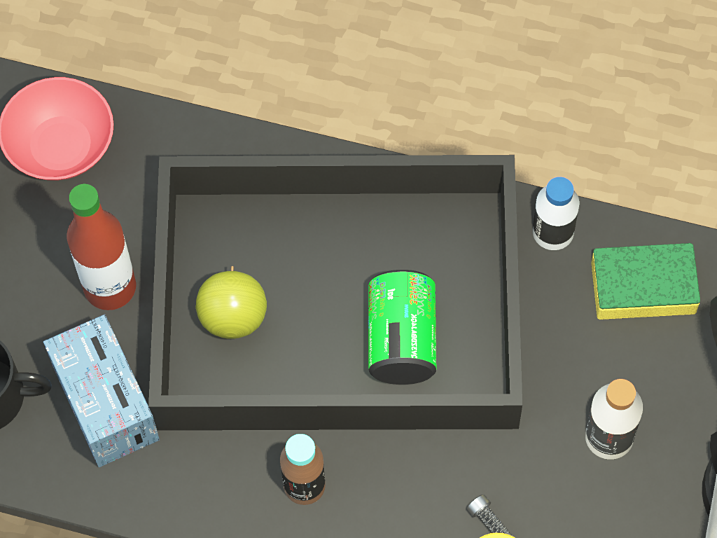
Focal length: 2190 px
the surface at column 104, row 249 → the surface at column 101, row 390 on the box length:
0.15 m.
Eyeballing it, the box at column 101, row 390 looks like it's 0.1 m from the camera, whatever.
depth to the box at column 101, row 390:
2.35 m.
